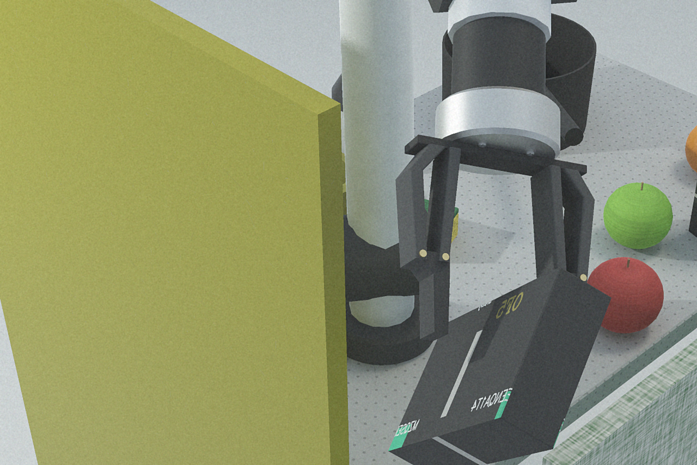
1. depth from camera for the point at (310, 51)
3418 millimetres
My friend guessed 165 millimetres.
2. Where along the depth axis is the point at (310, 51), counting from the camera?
3418 millimetres
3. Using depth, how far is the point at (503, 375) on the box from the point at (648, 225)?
780 millimetres
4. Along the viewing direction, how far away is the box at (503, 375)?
729 millimetres
